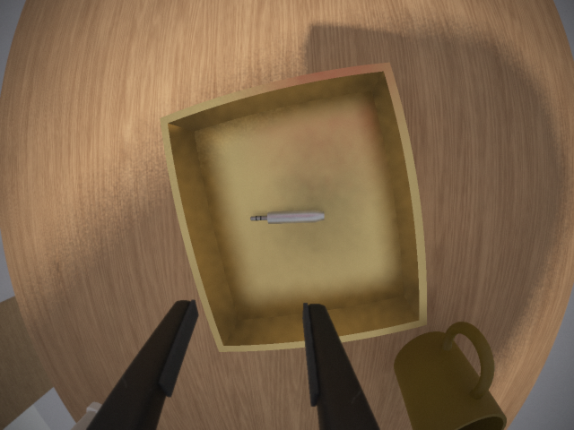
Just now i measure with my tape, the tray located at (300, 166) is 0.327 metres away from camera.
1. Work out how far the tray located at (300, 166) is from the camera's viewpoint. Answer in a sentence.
Seen from the camera, the tray located at (300, 166) lies at a depth of 0.327 metres.
